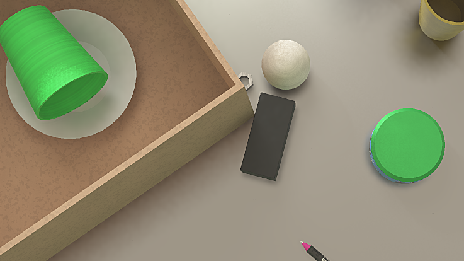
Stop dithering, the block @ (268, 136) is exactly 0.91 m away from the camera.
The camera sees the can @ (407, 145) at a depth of 0.91 m.
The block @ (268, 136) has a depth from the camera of 0.91 m.
